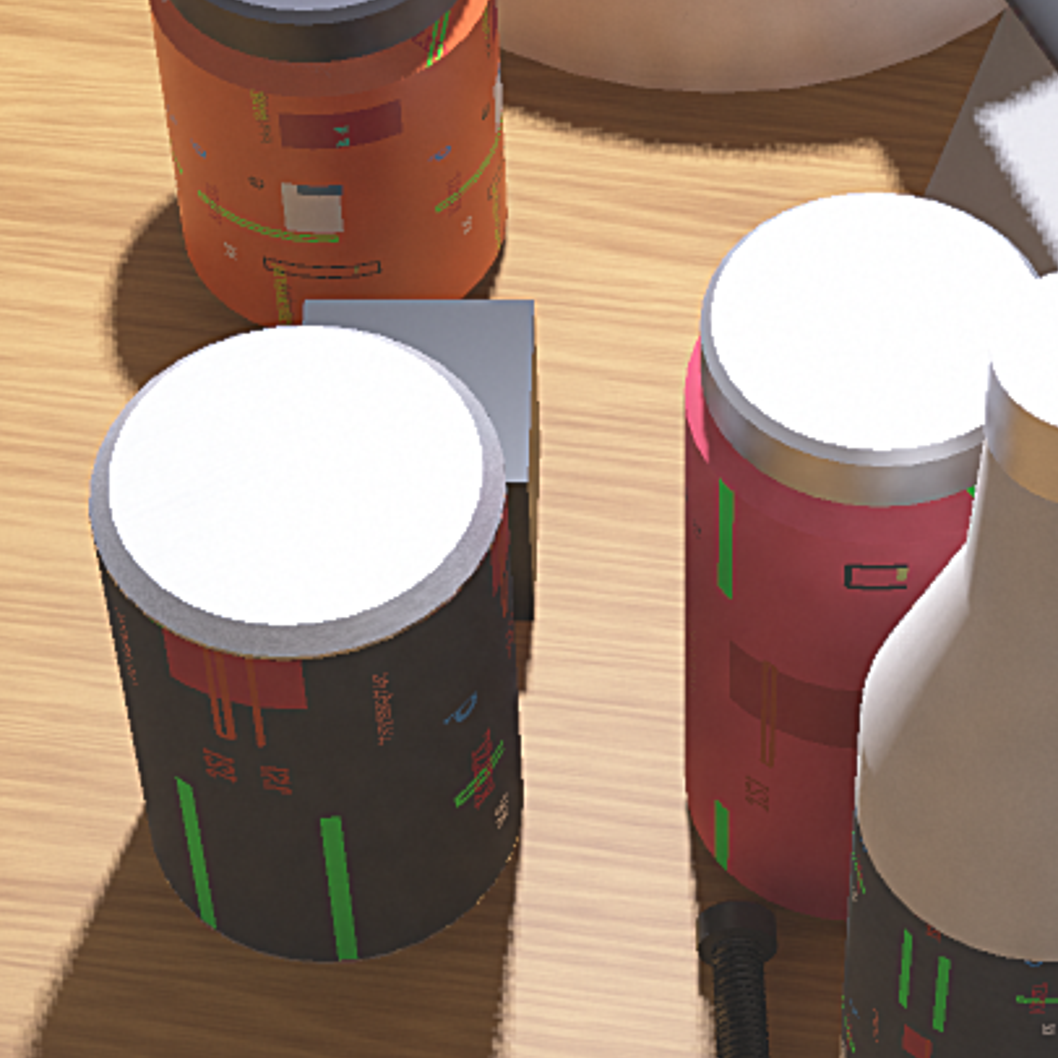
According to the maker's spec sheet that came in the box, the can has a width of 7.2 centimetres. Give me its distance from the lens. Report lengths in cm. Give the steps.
Actual size ≈ 7.2 cm (from the question)
Edges: (116, 656), (514, 633)
Size in the image = √((514 − 116)² + (656 − 633)²) = 399 px
Focal length ≈ 3940 px
Depth = focal length × actual size / size in the image = 3940 × 7.2 / 399 = 71.1 cm
